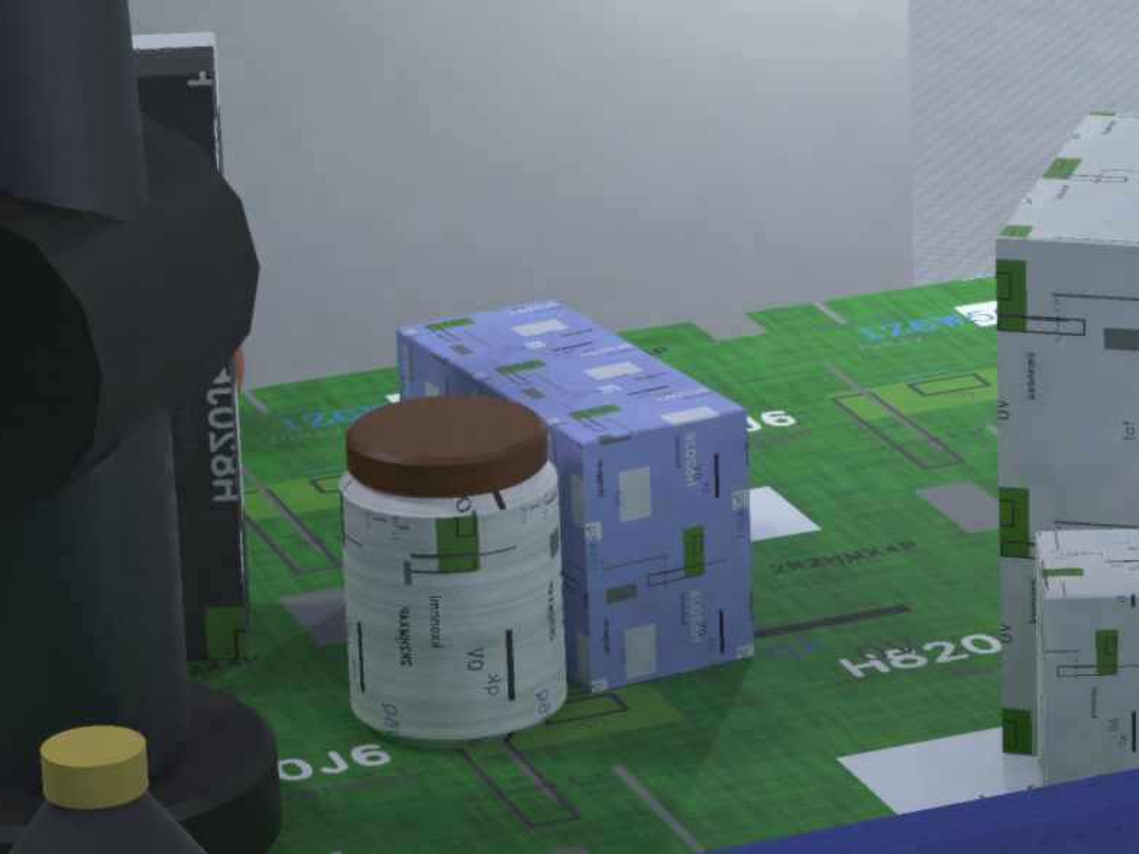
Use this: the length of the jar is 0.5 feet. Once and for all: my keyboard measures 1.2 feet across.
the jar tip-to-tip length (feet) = 0.5
